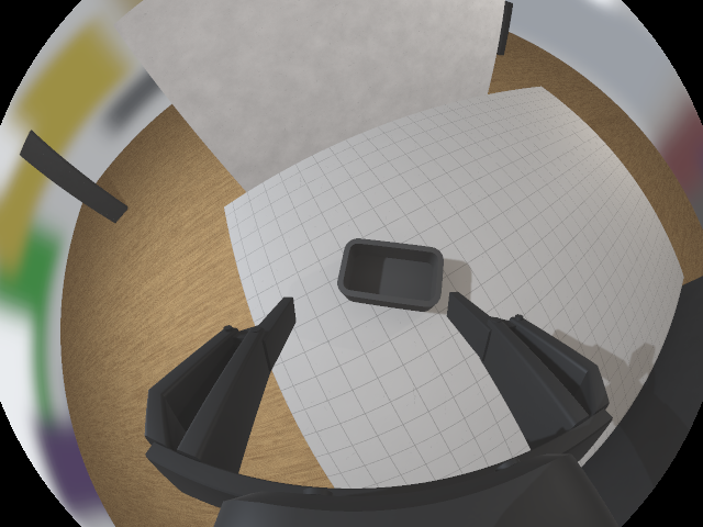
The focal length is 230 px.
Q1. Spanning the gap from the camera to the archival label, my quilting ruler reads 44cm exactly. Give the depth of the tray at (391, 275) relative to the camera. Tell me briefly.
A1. 31.5cm, roughly.

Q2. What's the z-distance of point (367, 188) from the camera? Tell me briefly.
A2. It's about 37.2cm away.

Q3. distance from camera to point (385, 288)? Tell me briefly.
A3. 31cm, roughly.

